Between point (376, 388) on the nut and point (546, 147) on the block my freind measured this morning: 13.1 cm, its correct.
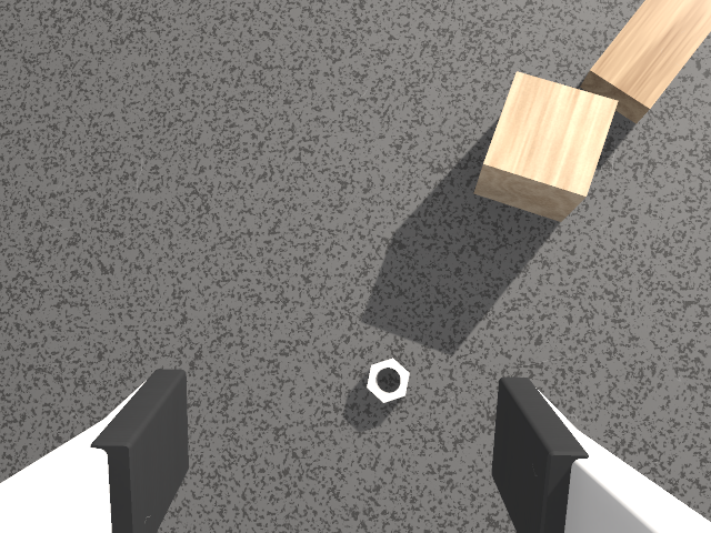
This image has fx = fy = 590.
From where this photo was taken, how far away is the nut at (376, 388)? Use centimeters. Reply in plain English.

27.6 cm from the camera.

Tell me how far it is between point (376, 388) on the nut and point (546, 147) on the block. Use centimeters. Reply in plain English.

That's given as 13.1 cm.

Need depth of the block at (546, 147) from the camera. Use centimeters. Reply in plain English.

25.1 cm from the camera.

